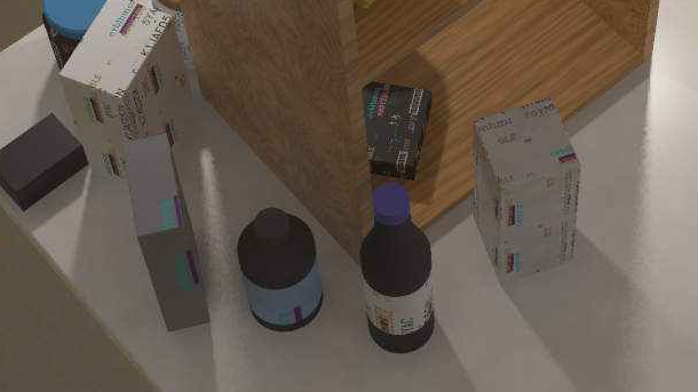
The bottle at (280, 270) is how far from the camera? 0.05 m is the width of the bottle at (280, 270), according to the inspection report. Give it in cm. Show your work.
True size ≈ 5.0 cm (from the question)
Opposite edges: (243, 276), (317, 262)
Size in pixels = √((317 - 243)² + (276 - 262)²) = 75 px
Focal length ≈ 1870 px
Distance from the camera = focal length × true size / size in pixels = 1870 × 5.0 / 75 = 124.7 cm
